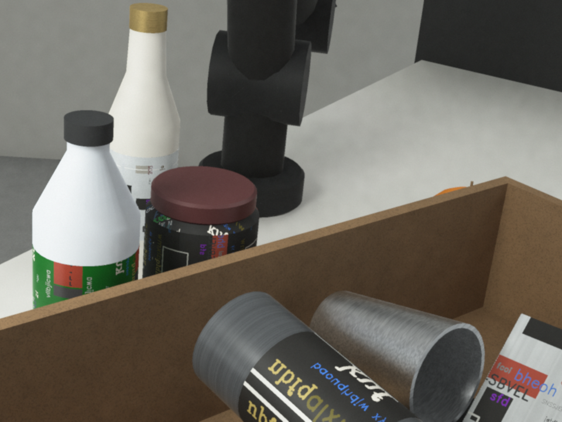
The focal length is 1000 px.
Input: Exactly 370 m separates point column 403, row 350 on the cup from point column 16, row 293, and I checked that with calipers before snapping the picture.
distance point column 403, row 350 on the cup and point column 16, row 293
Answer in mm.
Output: About 367 mm, going by the photo. Is 370 m a typo?
